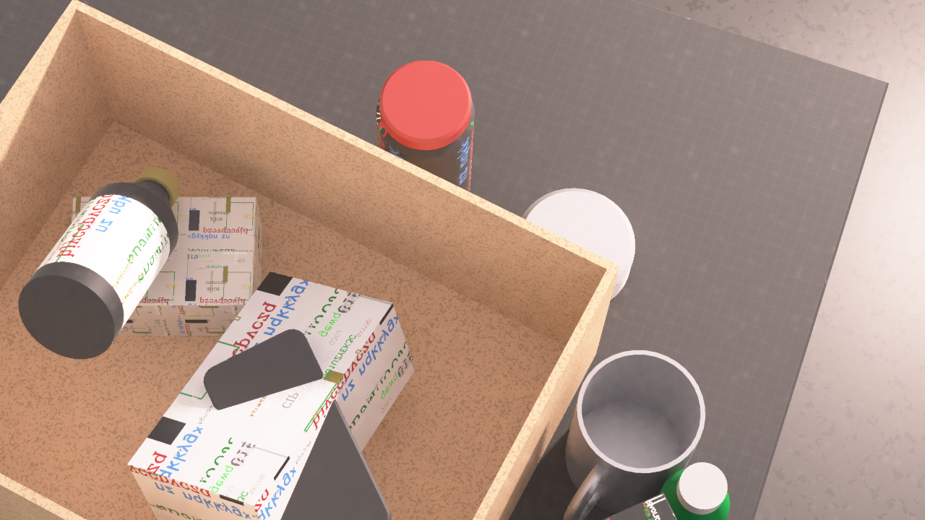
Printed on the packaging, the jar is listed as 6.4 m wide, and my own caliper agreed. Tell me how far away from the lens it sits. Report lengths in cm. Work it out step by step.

6.4 m can't be right, so I'll go by the picture.
Real size ≈ 6.4 cm
Edges: (377, 121), (473, 127)
Size in the image = √((473 - 377)² + (127 - 121)²) = 96 px
Focal length ≈ 1910 px
Distance from the camera = focal length · real size / size in the image = 1910 · 6.4 / 96 = 127.3 cm
